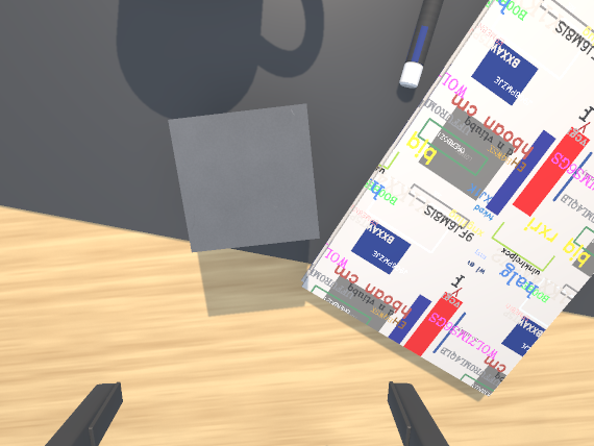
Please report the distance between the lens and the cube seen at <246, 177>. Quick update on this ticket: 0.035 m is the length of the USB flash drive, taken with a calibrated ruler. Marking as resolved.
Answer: 0.175 m.
